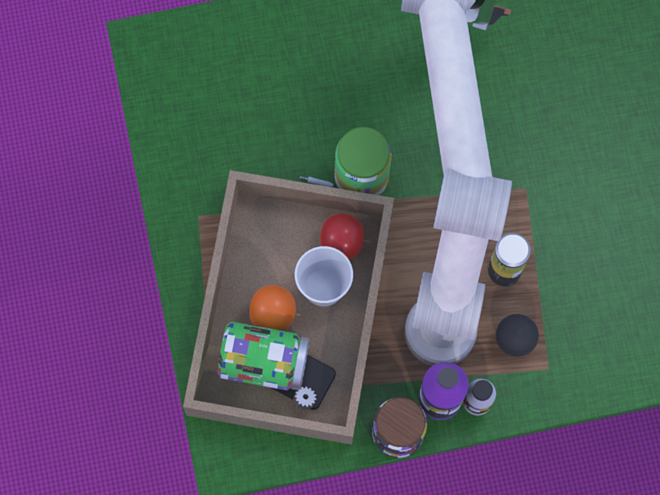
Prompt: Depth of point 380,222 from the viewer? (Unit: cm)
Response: 290 cm

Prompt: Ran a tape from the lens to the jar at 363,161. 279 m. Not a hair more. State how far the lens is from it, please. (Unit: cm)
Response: It looks closer to 279 cm, so I'd double-check that 279 m.

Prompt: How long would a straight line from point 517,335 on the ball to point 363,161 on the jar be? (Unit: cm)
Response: 35 cm

